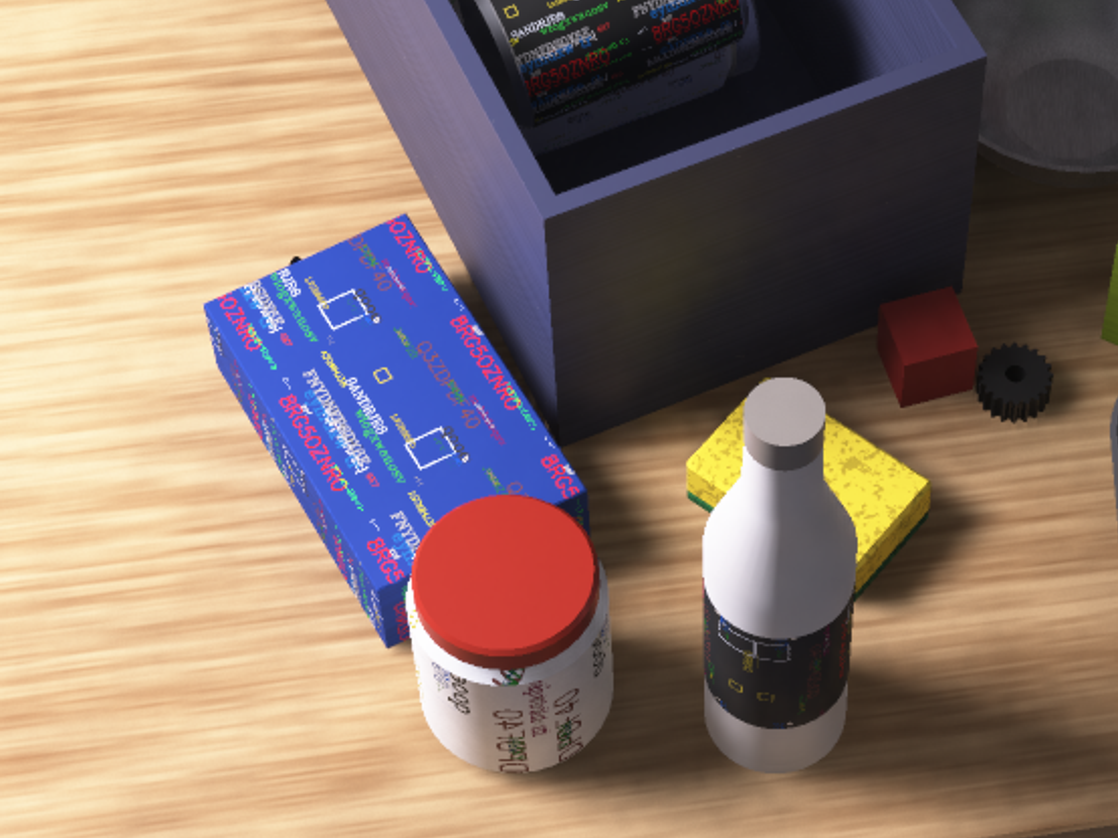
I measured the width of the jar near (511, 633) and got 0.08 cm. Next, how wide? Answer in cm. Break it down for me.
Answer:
0.08 cm can't be right, so I'll go by the picture.
Depth ≈ 134.7 cm
Endpoints: (412, 647), (608, 619)
Size in the image = √((608 - 412)² + (647 - 619)²) = 198 px
Focal length ≈ 3360 px
Physical size = depth × size in the image / focal length = 134.7 × 198 / 3360 = 7.9 cm
